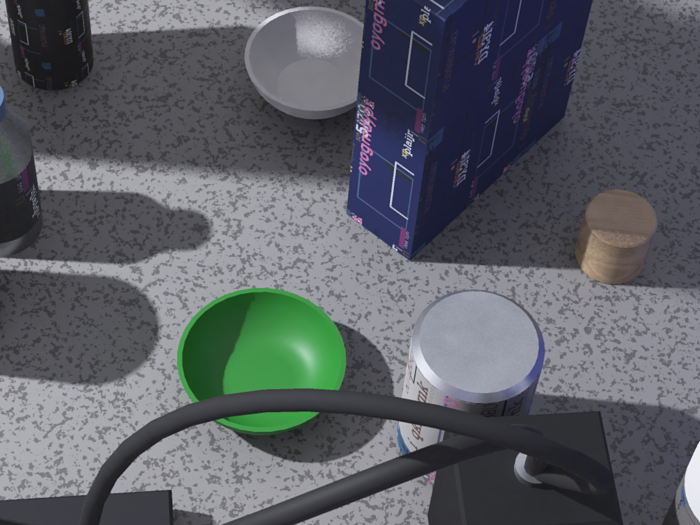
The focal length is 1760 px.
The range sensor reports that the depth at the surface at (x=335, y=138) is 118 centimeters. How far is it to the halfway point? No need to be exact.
59 centimeters
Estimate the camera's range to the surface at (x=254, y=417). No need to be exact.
105 centimeters
